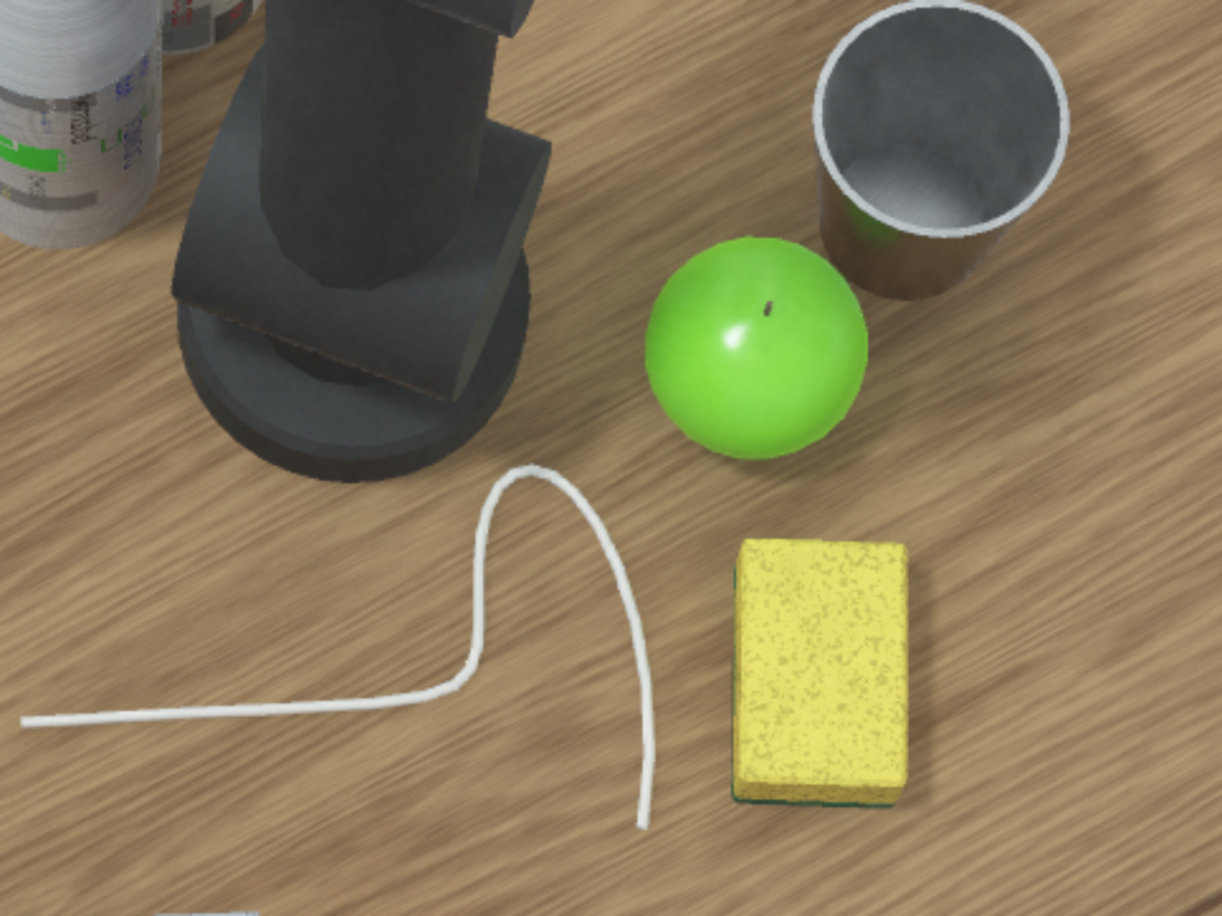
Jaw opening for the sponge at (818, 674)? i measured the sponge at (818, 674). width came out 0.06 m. The answer is 0.06 m.
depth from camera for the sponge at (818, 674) 2.09 m from the camera.
